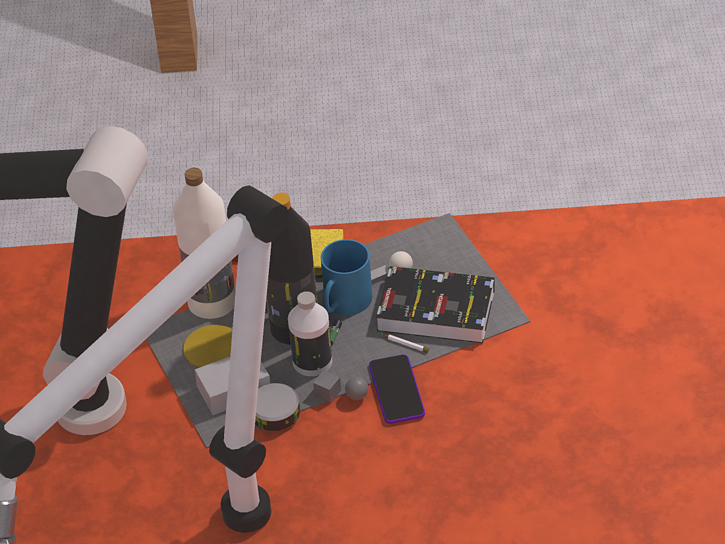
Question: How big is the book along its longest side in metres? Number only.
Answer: 0.19

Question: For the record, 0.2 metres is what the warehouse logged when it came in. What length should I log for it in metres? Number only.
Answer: 0.2

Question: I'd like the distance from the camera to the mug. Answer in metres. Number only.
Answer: 3.75

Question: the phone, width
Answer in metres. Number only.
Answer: 0.07

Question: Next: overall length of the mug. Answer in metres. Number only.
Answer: 0.14

